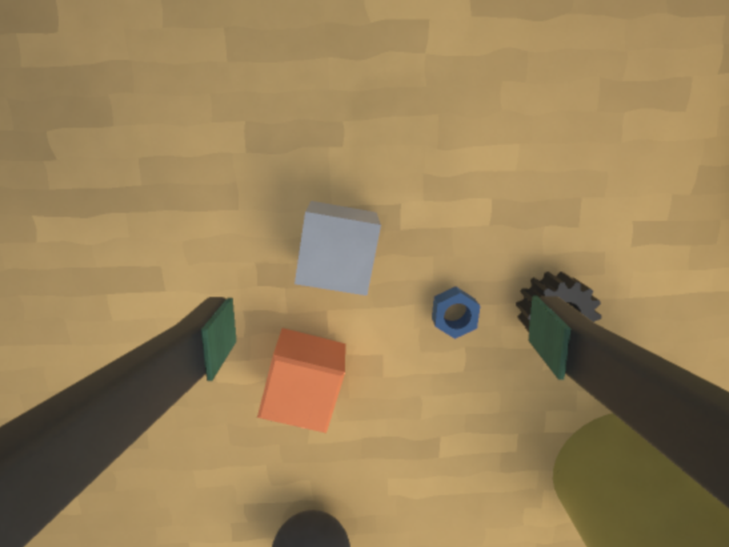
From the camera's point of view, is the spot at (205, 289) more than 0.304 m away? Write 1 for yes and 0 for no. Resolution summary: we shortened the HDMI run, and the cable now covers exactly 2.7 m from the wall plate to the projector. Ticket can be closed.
0
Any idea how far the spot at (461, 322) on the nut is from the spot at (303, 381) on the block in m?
0.077 m
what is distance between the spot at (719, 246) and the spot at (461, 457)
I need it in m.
0.158 m
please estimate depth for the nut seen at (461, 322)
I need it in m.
0.221 m
